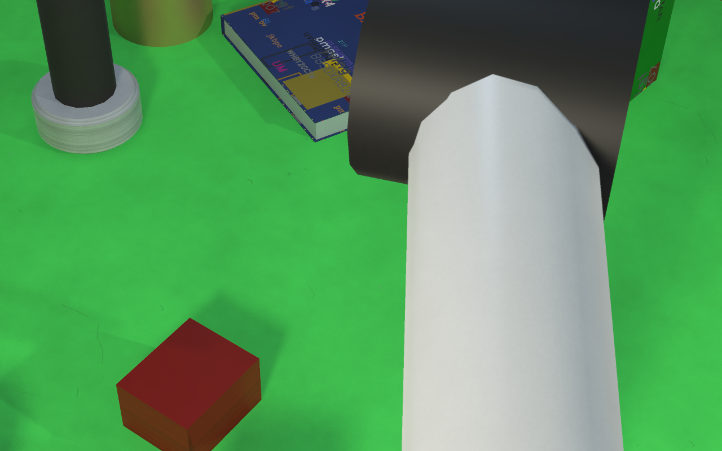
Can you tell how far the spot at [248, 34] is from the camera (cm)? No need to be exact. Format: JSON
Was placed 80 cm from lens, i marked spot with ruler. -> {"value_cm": 80}
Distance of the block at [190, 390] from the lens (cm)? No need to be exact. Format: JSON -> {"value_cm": 58}
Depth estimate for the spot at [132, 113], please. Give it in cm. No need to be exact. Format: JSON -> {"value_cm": 74}
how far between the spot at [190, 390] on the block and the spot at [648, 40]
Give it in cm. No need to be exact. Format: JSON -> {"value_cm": 36}
